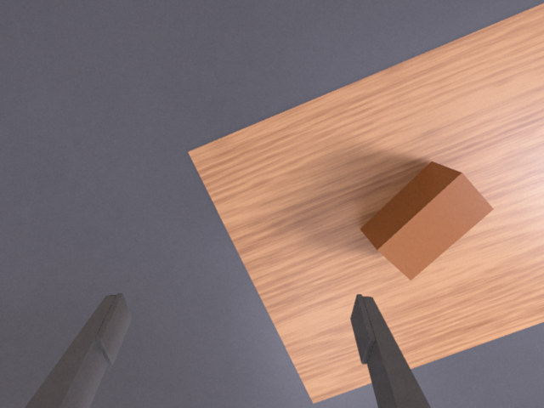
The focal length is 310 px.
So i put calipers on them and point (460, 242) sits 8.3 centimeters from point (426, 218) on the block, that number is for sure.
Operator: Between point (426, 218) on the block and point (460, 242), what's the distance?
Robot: Point (426, 218) on the block and point (460, 242) are 8.3 centimeters apart.
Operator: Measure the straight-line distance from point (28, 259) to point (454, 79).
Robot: From point (28, 259) to point (454, 79) it is 36.7 centimeters.
